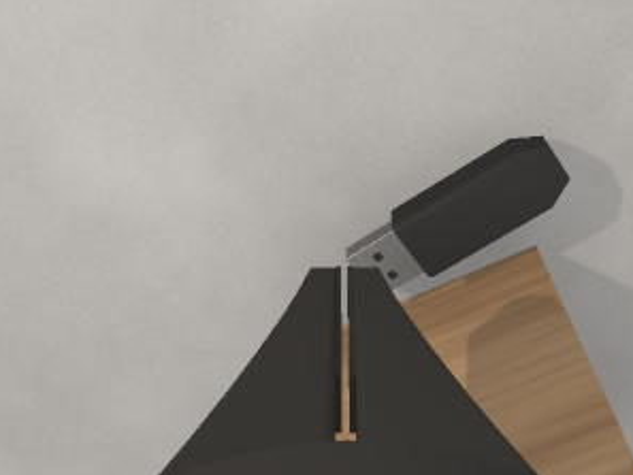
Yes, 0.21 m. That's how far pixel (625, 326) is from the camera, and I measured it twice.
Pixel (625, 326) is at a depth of 0.21 m.
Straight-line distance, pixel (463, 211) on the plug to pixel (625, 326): 0.066 m.
